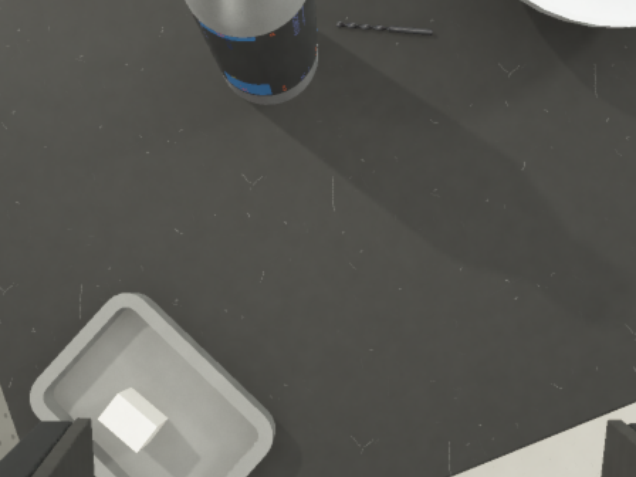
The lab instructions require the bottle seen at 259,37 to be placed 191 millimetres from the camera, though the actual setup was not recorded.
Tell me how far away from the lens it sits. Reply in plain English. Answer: Estimated at 245 millimetres.
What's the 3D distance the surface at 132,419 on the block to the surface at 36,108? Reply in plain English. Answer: Roughly 197 millimetres in a straight line.
